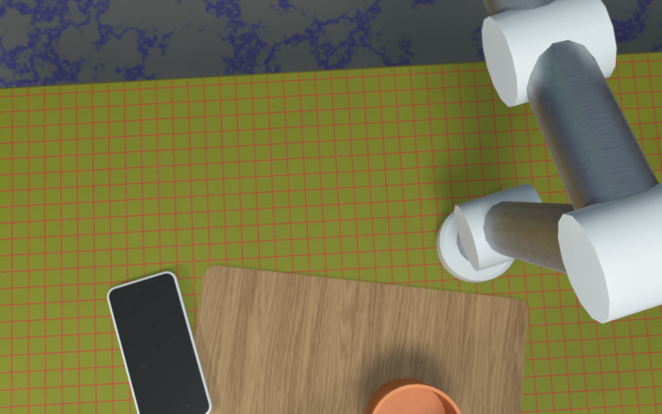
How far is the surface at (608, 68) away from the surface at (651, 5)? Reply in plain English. Estimated: 1.266 m.
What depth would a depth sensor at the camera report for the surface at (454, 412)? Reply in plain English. Maybe 0.757 m.
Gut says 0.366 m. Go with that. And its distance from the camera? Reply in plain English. Somewhere near 0.757 m.
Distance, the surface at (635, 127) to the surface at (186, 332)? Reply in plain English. Close to 0.521 m.
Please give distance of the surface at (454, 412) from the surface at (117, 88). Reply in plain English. Approximately 0.486 m.
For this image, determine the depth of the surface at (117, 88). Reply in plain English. Looks like 0.893 m.
